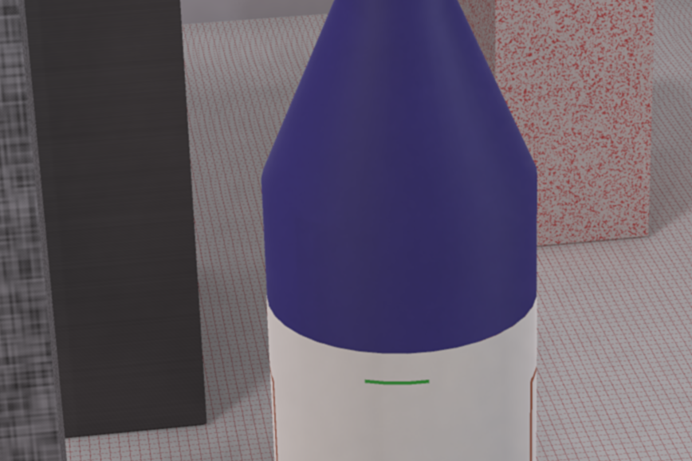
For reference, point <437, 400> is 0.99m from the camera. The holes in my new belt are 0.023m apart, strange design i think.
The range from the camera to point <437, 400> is 0.99m.
